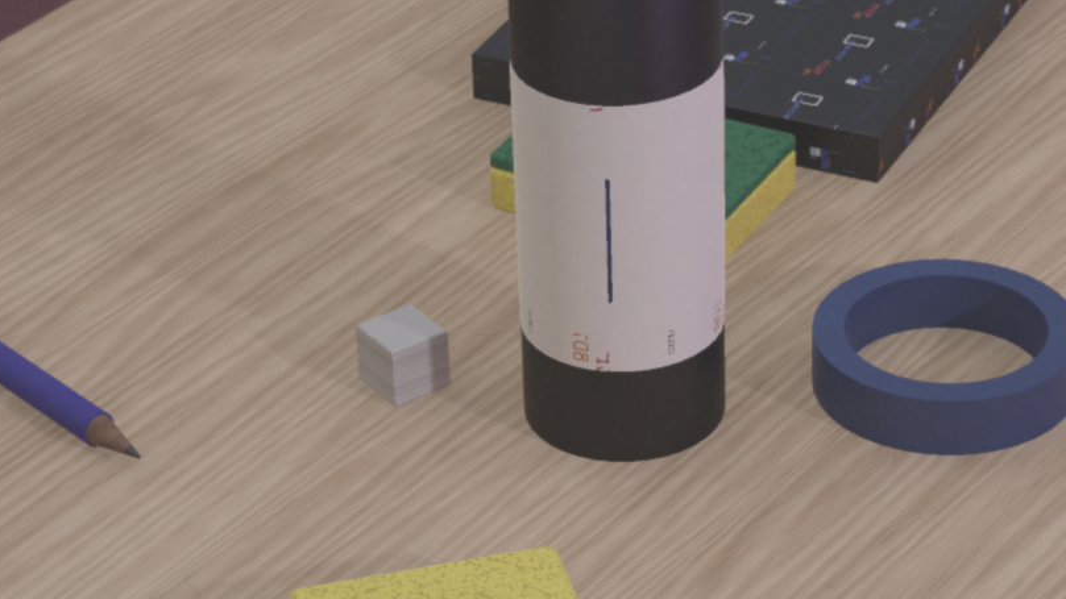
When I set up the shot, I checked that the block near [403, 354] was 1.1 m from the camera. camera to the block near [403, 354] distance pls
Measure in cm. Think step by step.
Distance from the camera: about 110.0 cm (from the question)
No estimate is needed, so the answer is 110.0 cm.
